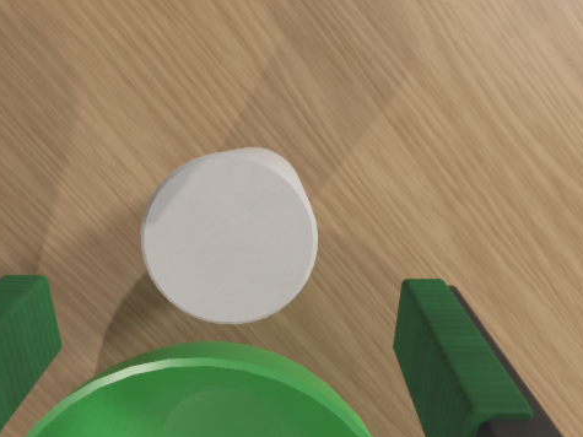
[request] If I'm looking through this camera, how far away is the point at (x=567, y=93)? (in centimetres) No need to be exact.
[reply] Close to 18 cm.
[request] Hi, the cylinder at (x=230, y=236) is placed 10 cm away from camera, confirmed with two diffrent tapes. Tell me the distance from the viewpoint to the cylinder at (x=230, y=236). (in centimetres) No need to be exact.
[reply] According to the information above, 10 cm.
